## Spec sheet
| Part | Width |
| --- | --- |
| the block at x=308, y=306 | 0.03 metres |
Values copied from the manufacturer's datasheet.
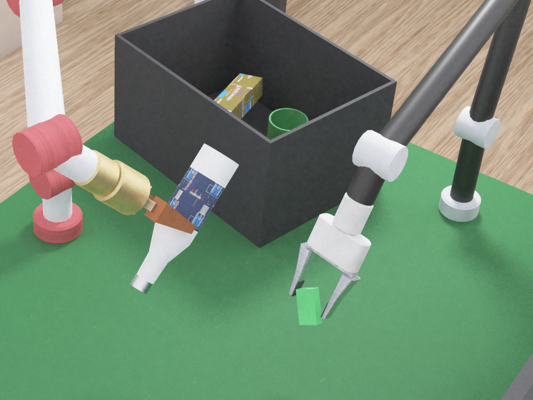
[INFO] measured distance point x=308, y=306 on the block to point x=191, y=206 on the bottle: 0.2 metres
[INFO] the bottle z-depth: 1.6 metres
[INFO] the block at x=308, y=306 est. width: 0.03 metres
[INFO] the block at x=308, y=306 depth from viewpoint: 1.64 metres
